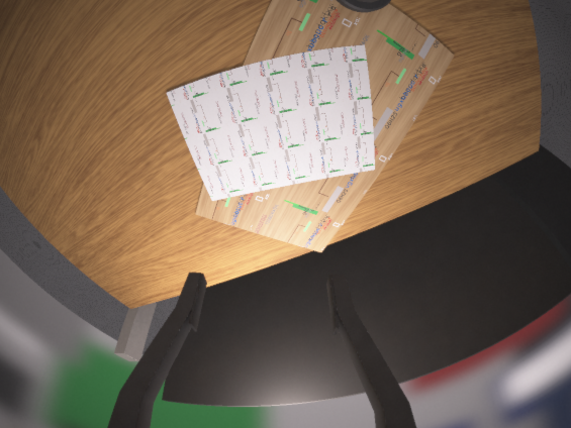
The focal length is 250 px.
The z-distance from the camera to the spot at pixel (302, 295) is 74.6 centimeters.
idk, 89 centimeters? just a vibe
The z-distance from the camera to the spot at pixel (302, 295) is 74.6 centimeters.
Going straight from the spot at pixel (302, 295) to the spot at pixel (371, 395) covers 68.5 centimeters.
